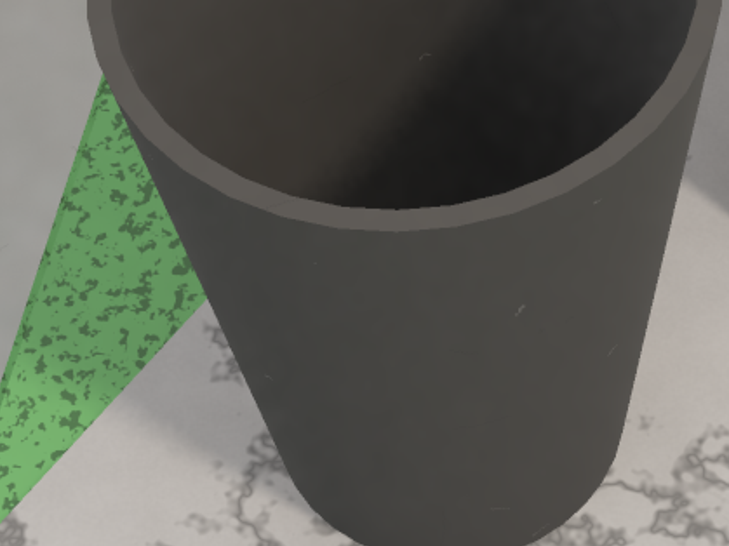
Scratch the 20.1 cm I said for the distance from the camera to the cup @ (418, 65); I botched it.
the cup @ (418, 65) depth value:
38.5 cm
